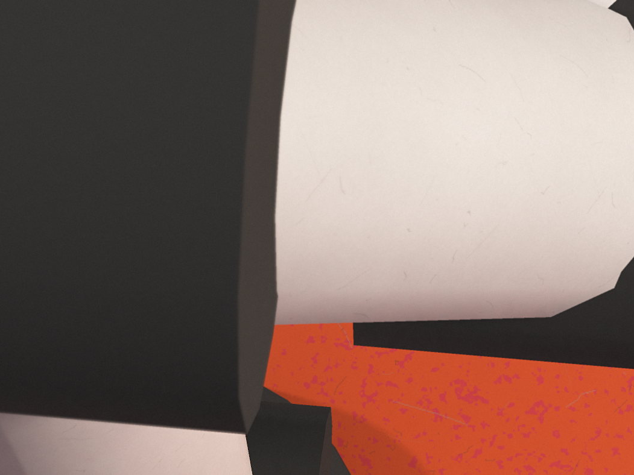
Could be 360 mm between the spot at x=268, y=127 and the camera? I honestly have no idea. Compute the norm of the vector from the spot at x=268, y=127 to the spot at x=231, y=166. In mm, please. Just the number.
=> 33
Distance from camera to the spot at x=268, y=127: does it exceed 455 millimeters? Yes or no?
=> no
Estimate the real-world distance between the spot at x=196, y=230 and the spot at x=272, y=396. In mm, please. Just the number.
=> 429
